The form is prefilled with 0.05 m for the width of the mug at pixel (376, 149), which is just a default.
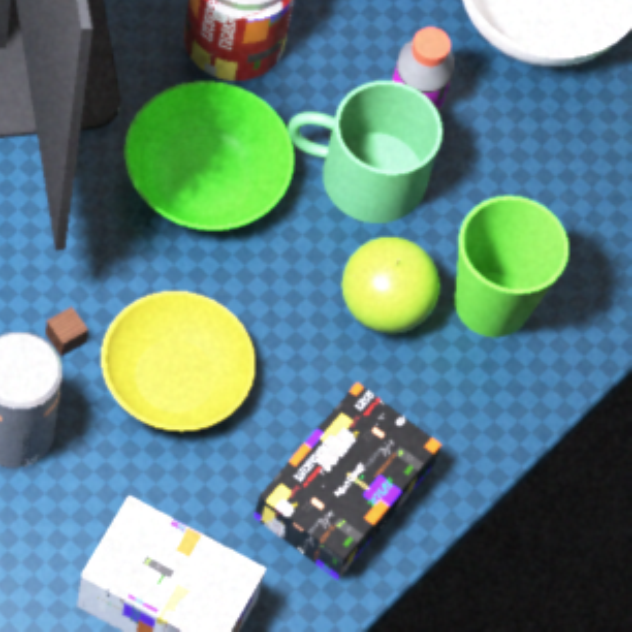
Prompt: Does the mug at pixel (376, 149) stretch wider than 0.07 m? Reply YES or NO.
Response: YES

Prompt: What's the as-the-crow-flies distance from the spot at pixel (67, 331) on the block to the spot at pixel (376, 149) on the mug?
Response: Roughly 0.33 m

